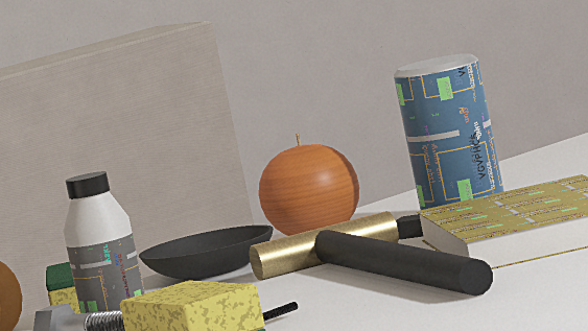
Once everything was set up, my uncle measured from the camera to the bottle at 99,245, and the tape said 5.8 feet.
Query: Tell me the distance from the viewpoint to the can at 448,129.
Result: Approx. 6.3 feet.
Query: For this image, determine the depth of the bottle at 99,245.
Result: 5.8 feet.
